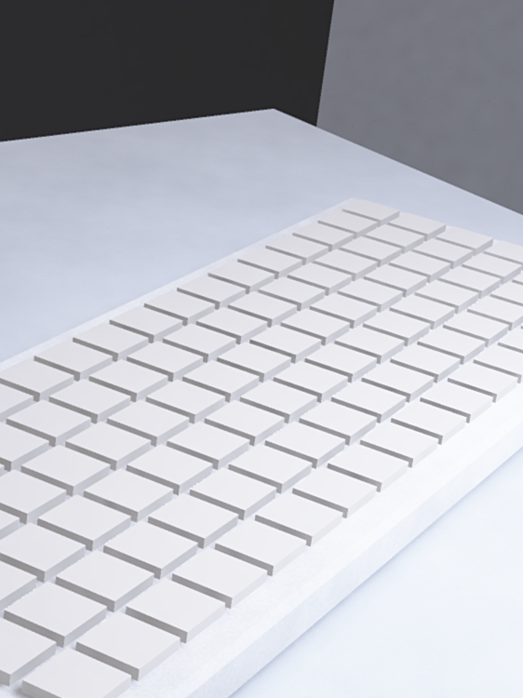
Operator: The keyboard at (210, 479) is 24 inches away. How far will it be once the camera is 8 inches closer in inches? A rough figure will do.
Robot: 16 inches
